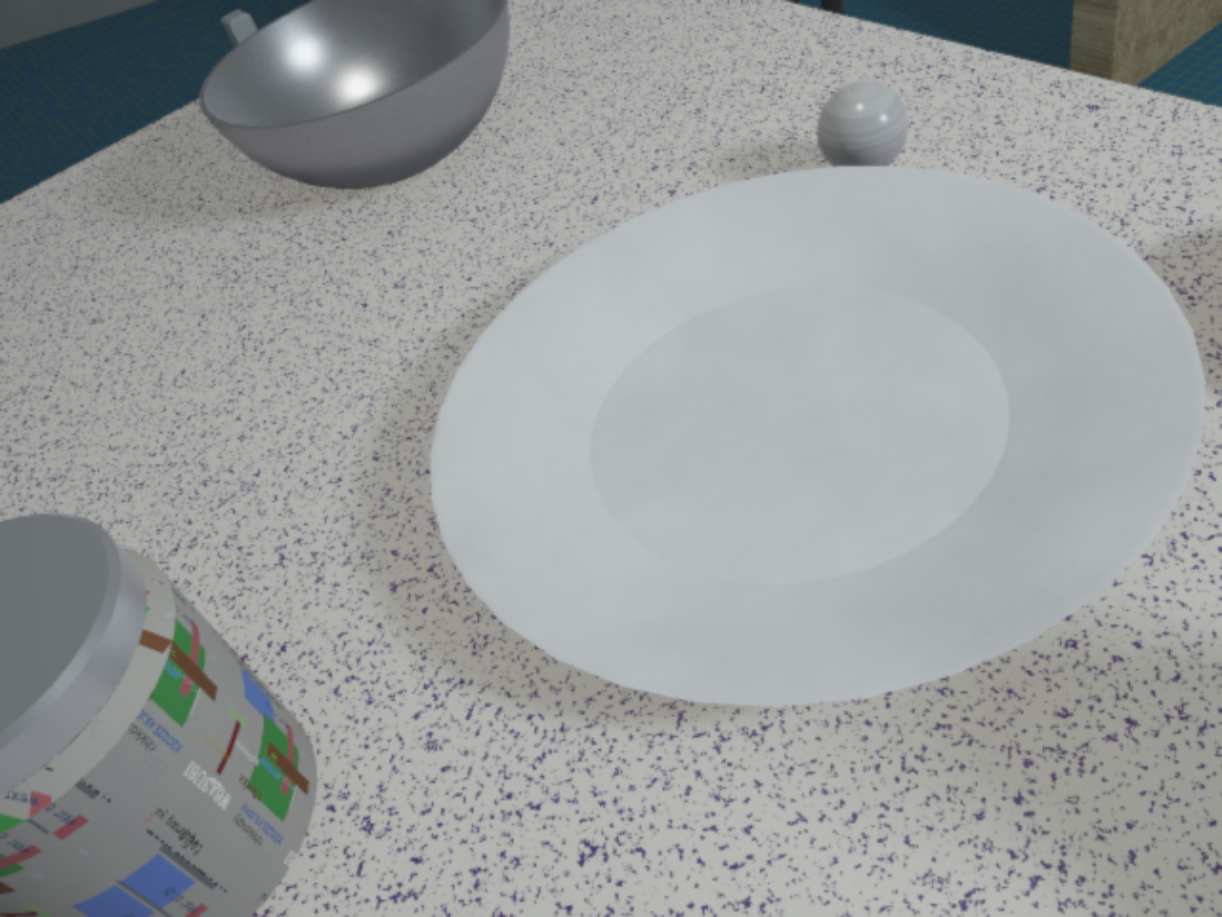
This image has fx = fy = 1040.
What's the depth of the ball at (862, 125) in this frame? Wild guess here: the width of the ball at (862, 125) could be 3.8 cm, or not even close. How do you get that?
Real span: about 3.8 cm
Endpoints: (818, 123), (907, 123)
Apparent span = 907 - 818 = 89 px
Depth = focal length * real span / apparent span = 1040 * 3.8 / 89 = 44.4 cm
